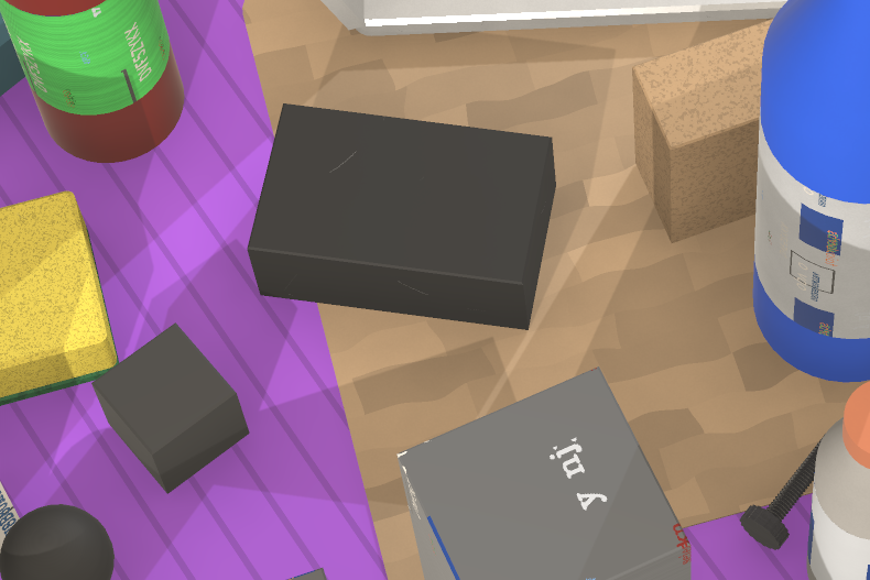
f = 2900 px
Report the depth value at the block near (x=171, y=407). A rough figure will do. approximately 1.12 metres
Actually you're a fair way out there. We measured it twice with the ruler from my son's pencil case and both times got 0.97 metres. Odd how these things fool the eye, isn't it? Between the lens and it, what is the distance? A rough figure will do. 0.97 metres
